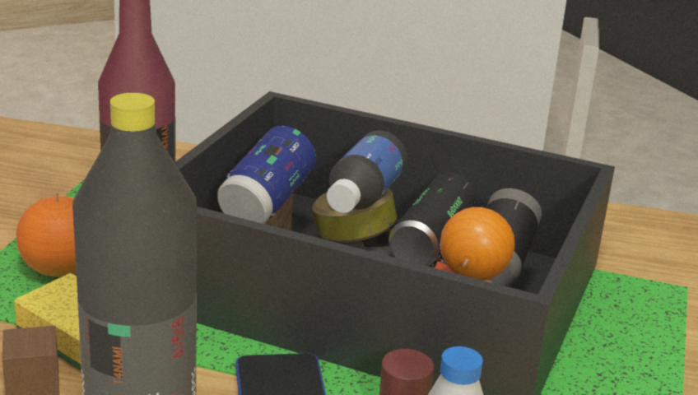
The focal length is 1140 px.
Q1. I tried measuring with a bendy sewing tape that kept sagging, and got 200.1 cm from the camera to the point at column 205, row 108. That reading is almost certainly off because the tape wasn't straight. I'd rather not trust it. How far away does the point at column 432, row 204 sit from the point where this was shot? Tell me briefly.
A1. Its depth is about 116.1 cm.

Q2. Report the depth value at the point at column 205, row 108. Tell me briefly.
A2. Roughly 233 cm from the viewpoint.

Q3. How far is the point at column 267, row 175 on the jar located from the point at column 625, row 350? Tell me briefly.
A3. About 38.8 cm.

